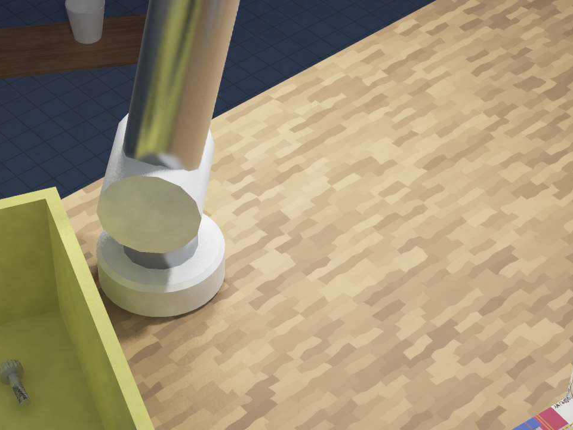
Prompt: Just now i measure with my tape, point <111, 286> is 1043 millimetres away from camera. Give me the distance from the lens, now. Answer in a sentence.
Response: The depth of point <111, 286> is 1043 millimetres.

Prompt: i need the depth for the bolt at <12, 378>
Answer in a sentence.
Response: The z-distance from the camera to the bolt at <12, 378> is 978 millimetres.

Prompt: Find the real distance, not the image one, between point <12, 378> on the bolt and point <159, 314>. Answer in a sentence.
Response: The vector from point <12, 378> on the bolt to point <159, 314> has a length of 127 millimetres.

